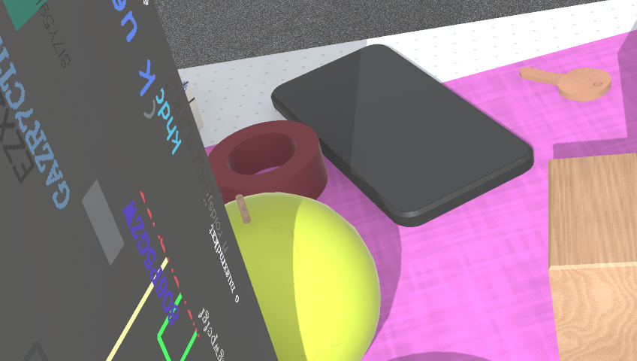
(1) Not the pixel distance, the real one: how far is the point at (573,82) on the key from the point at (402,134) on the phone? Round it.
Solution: Roughly 8 centimetres
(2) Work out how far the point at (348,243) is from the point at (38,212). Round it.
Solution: Roughly 16 centimetres
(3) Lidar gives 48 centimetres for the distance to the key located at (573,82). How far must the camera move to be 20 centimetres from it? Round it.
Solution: 28 centimetres
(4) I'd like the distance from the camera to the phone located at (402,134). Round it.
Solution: Roughly 47 centimetres
